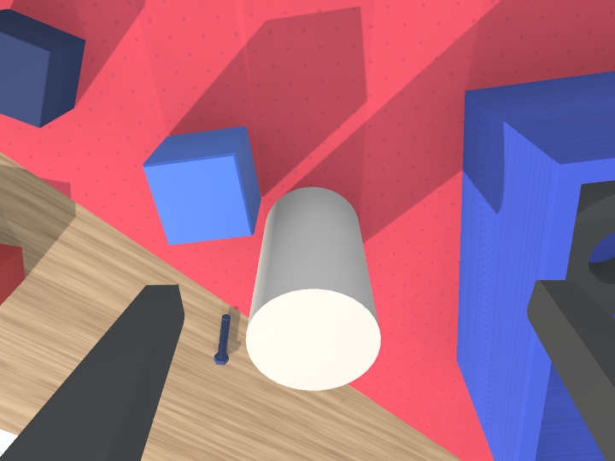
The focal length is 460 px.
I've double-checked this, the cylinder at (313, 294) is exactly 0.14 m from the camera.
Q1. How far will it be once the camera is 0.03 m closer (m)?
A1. Going by the figure you gave, it's 0.11 m.

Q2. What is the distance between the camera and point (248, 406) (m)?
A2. The depth is 0.276 m.

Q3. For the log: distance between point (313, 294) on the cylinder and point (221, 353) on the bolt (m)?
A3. Straight line: 0.126 m.

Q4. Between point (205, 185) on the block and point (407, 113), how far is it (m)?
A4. 0.086 m

